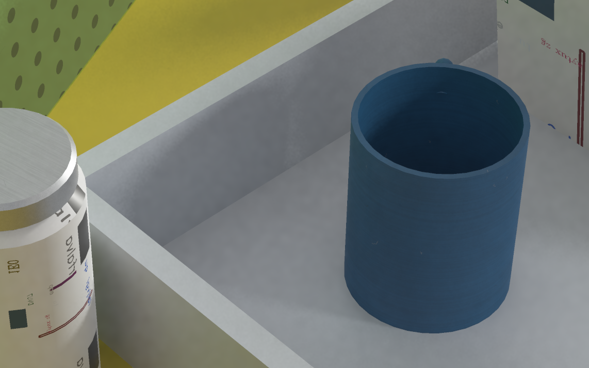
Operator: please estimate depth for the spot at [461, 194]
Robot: Approximately 32.5 in.
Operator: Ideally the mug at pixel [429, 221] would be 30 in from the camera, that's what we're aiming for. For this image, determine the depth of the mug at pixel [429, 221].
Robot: It's roughly 32.9 in from the lens.
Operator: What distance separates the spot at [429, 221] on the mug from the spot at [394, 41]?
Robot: Somewhere around 6.6 in.
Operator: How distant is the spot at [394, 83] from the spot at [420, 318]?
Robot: My estimate is 4.3 in.
